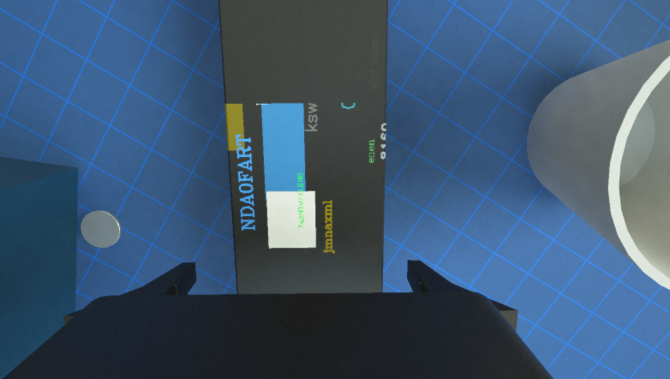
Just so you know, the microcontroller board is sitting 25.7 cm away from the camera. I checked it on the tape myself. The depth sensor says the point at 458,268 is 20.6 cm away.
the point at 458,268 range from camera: 20.6 cm
